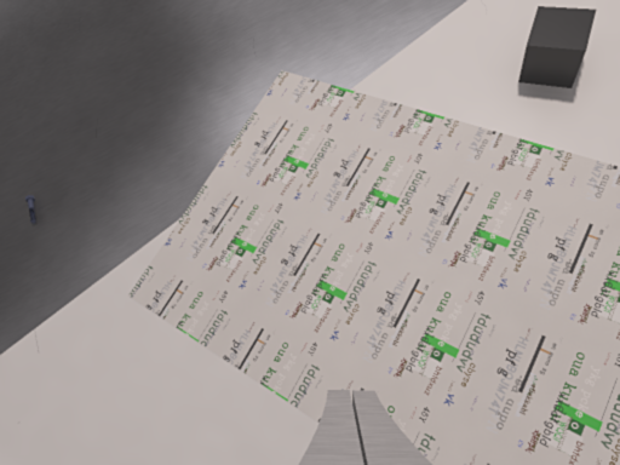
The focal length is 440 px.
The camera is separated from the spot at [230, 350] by 275mm.
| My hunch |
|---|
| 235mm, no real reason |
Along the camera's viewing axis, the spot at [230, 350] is 275mm out.
